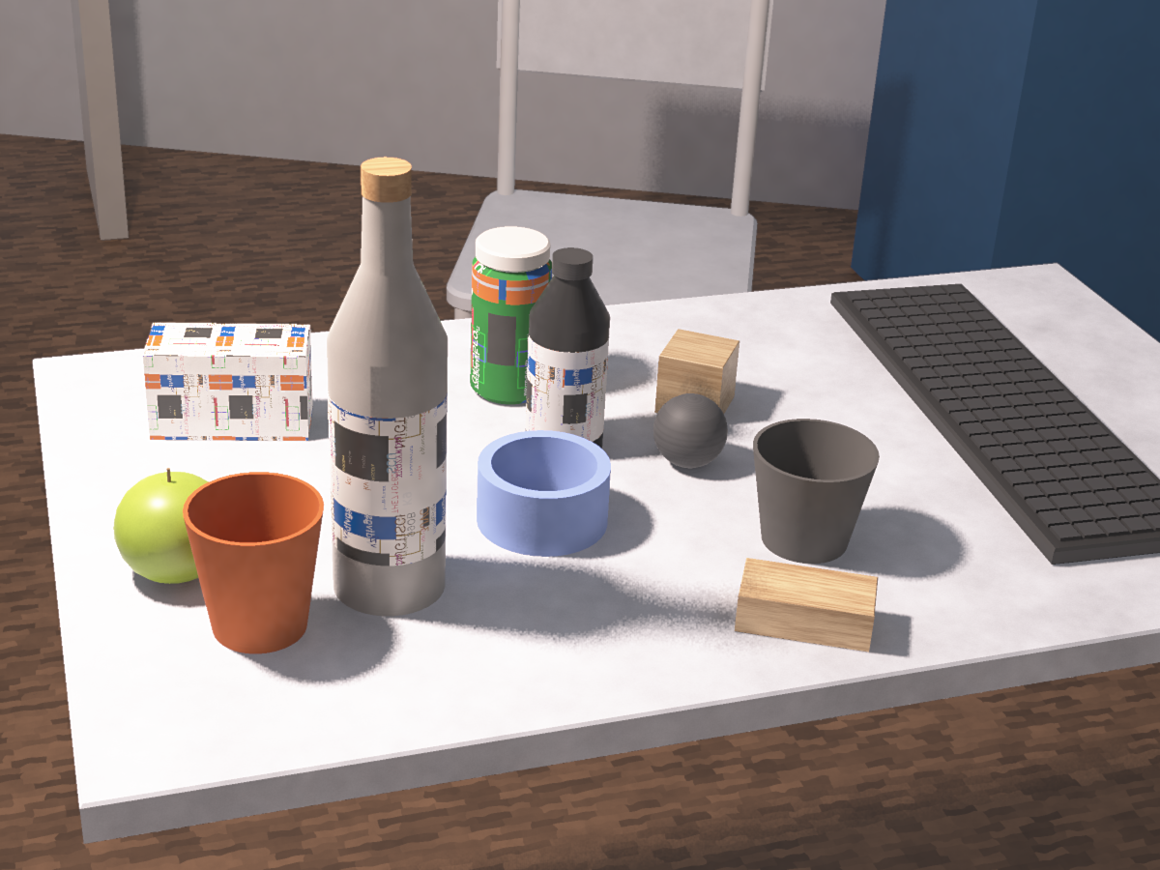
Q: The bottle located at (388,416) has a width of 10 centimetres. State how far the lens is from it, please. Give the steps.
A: Real size ≈ 10.0 cm (from the question)
Opposite edges: (328, 386), (447, 386)
Apparent size = 447 − 328 = 119 px
Focal length ≈ 1780 px
Depth = focal length × real size ÷ apparent size = 1780 × 10.0 ÷ 119 = 149.6 cm
